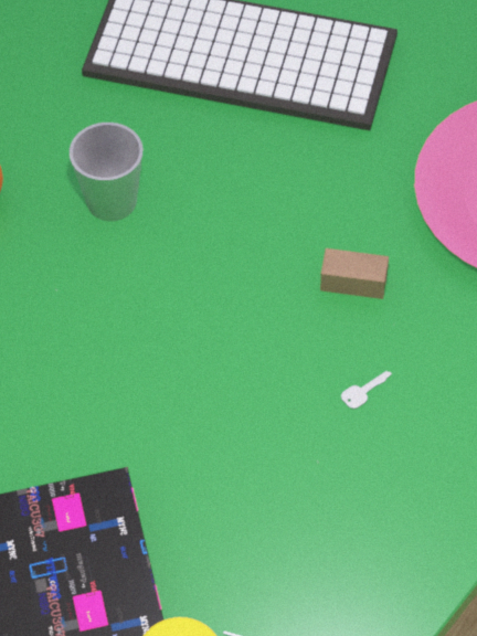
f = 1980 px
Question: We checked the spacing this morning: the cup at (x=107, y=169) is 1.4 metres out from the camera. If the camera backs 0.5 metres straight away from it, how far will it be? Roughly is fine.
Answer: 1.9 metres.

